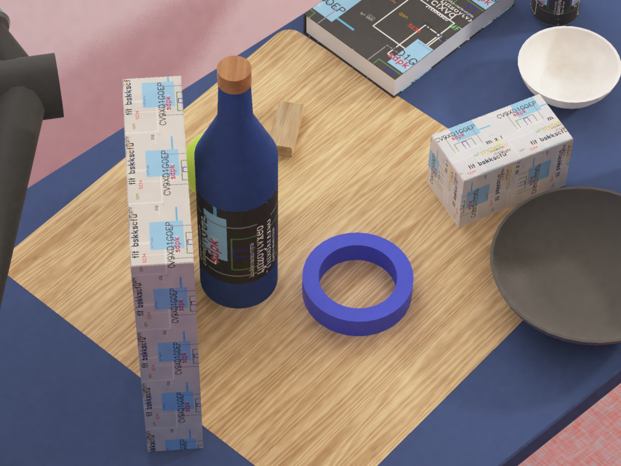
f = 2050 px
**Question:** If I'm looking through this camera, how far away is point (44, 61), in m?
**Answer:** Roughly 1.83 meters

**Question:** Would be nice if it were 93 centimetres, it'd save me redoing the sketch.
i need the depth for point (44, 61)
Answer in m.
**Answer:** Roughly 1.83 meters

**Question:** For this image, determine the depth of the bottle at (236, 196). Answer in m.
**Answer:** Roughly 1.85 meters

